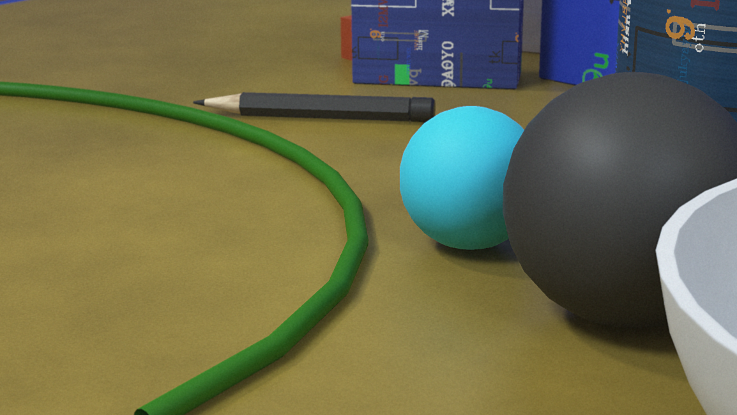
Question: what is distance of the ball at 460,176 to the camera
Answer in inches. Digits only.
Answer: 12.5

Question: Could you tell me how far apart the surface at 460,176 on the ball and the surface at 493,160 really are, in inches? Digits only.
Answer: 0.4

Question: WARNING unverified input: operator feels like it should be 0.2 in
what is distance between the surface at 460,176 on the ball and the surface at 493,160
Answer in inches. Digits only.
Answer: 0.4

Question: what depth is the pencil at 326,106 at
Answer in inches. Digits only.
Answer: 18.2

